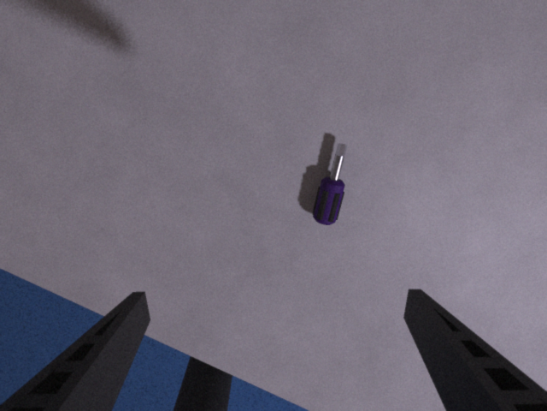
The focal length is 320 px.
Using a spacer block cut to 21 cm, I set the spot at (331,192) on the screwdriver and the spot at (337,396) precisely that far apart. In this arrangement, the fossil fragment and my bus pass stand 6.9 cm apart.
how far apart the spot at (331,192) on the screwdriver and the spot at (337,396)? 21 cm
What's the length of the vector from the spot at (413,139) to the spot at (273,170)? Approximately 10.1 cm
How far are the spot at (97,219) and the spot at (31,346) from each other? Approximately 113.5 cm
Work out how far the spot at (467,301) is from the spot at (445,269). Approximately 3.9 cm
